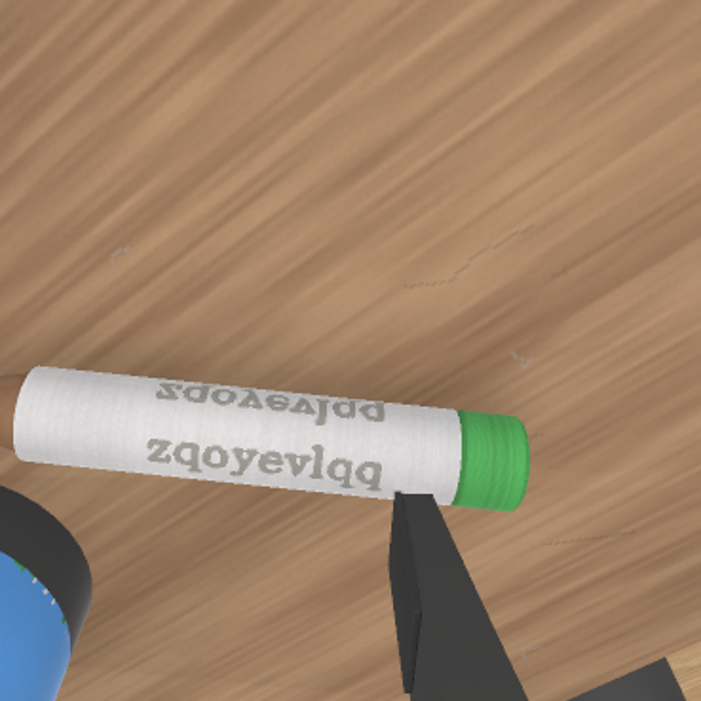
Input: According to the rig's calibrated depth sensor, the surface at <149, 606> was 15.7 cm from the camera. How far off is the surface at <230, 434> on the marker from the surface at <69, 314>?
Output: 3.6 cm
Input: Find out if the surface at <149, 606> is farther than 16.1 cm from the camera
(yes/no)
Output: no
